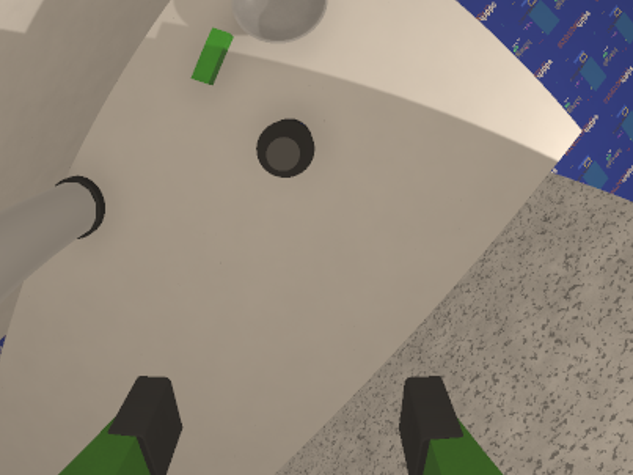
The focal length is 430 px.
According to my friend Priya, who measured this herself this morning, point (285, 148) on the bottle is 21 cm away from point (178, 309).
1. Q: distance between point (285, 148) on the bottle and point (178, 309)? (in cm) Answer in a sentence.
The direct distance between point (285, 148) on the bottle and point (178, 309) works out to 21 centimeters.
